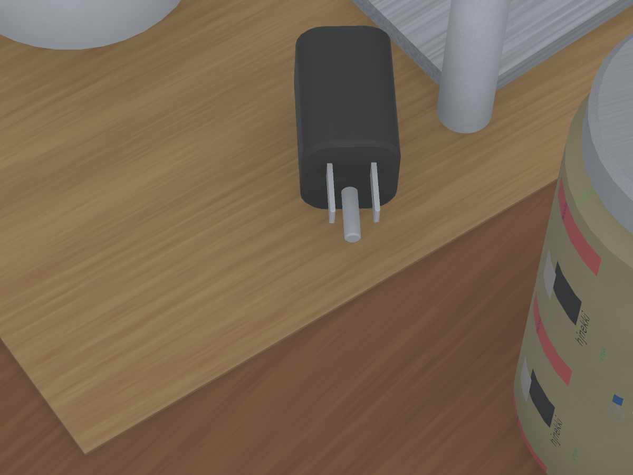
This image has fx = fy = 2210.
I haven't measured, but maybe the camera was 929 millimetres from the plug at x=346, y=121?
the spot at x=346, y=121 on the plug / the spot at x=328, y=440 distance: 92 millimetres.
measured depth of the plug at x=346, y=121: 631 millimetres.
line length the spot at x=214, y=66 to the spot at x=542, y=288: 165 millimetres.
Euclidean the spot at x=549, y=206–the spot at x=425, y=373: 70 millimetres.
